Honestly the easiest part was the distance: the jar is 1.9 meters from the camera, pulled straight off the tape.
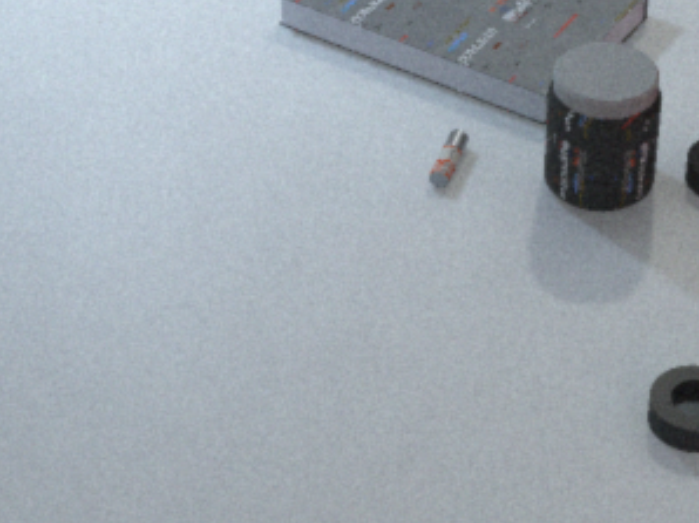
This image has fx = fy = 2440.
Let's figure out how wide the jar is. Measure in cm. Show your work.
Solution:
Distance = 190.0 cm, as given
Edges: (546, 123), (658, 129)
Size in the image = √((658 - 546)² + (129 - 123)²) = 112 px
Actual size = distance × size in the image / focal length = 190.0 × 112 / 2440 = 8.7 cm
